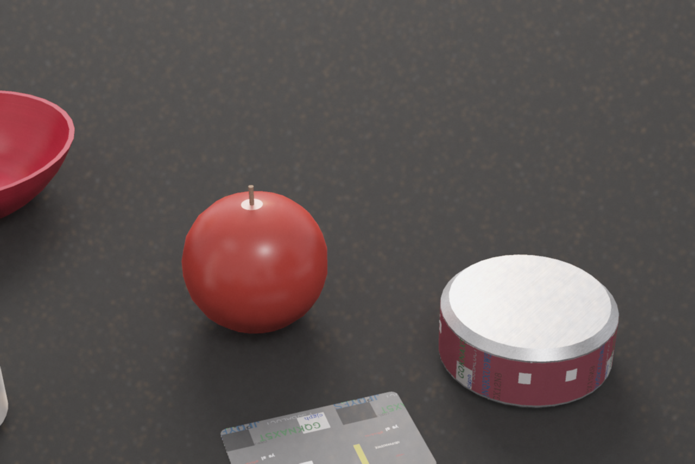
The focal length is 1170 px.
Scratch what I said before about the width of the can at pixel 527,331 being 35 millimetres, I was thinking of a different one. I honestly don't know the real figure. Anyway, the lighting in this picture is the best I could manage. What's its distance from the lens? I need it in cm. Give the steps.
True span ~ 8.2 cm
Endpoints: (439, 326), (615, 336)
Span in the image = sqrt((615 - 439)**2 + (336 - 326)**2) = 176 px
Depth = focal length * true span / span in the image = 1170 * 8.2 / 176 = 54.5 cm
